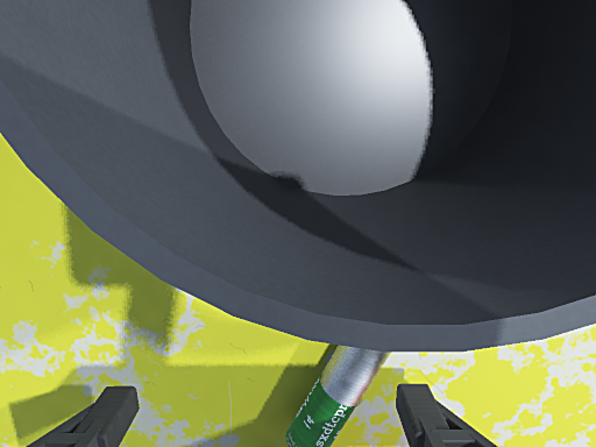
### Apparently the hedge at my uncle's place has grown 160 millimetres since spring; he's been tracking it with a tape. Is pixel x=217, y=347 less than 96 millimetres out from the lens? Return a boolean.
False

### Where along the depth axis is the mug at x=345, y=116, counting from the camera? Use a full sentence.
The mug at x=345, y=116 has a depth from the camera of 100 millimetres.

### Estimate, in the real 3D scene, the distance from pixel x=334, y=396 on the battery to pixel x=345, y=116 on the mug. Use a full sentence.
The Euclidean distance from pixel x=334, y=396 on the battery to pixel x=345, y=116 on the mug measures 82 millimetres.

